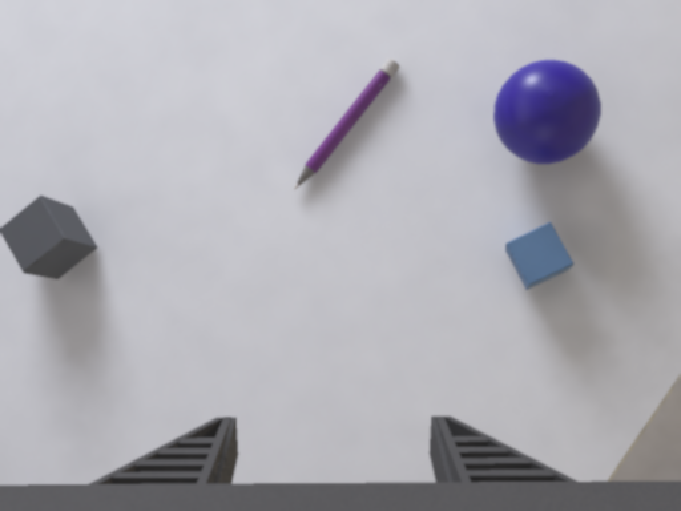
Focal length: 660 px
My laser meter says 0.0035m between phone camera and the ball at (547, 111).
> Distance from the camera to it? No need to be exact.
0.0035m can't be right. It looks like about 0.34m.
